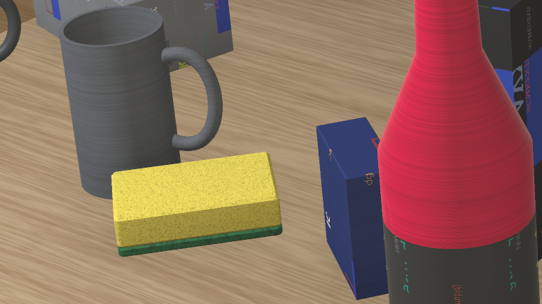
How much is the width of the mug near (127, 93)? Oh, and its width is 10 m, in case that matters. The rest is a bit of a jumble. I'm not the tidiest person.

10 m can't be right. It looks like about 10 cm.

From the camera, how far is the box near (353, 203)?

115.2 cm

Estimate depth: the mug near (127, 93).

128.2 cm

